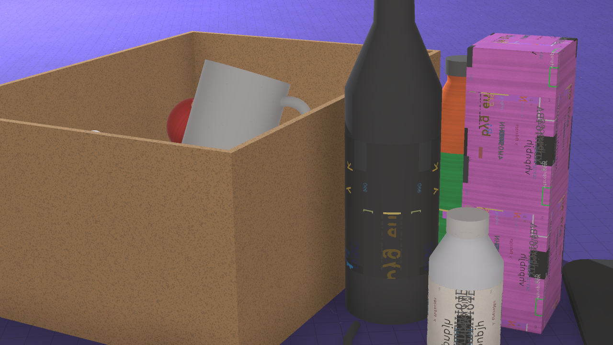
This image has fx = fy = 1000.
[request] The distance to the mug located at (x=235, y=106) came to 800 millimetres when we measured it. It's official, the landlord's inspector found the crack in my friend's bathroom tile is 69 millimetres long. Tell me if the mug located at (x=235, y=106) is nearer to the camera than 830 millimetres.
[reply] yes
